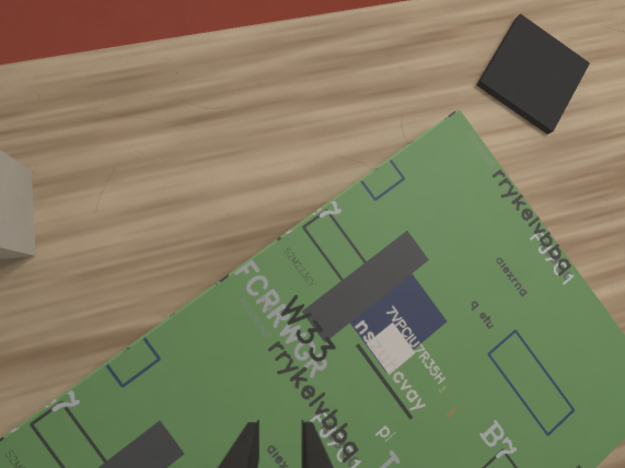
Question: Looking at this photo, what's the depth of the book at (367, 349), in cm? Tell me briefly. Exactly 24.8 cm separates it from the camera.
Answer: Based on your figure, 24.8 cm.

